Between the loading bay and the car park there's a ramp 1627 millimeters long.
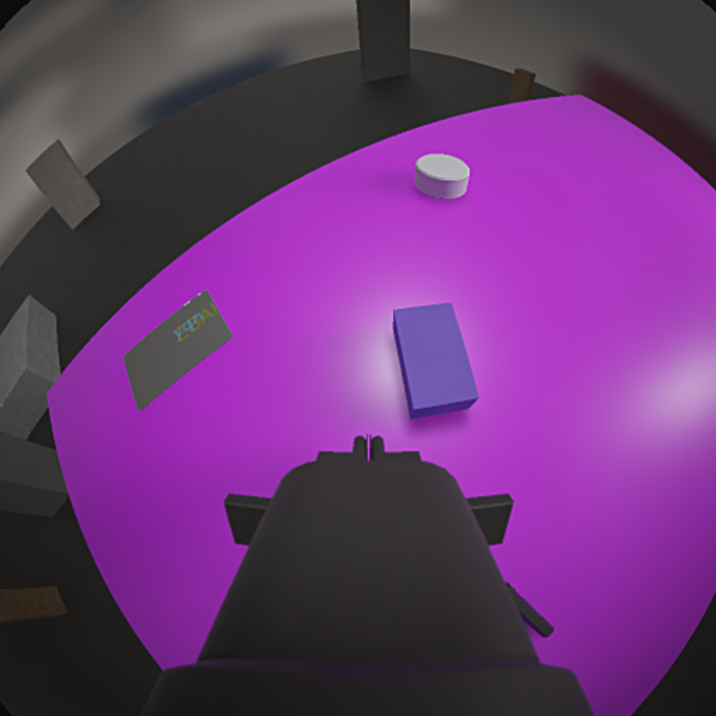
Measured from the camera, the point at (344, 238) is 215 millimeters away.
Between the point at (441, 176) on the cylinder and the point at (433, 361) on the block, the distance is 162 millimeters.
